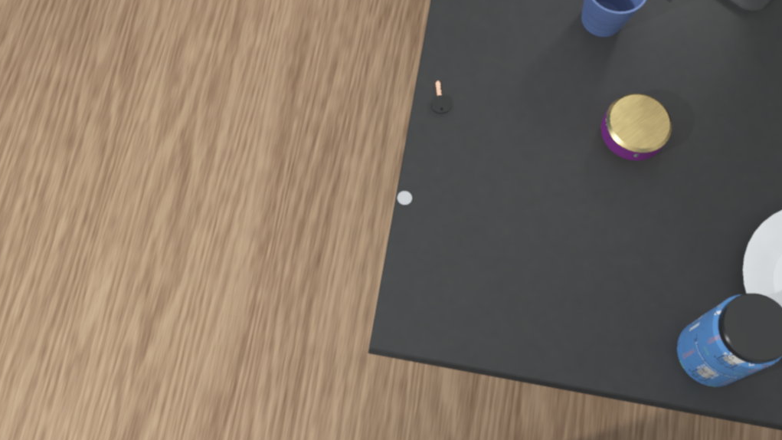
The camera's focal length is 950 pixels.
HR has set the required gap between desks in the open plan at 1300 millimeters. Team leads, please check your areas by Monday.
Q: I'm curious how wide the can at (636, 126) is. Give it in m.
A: 0.083
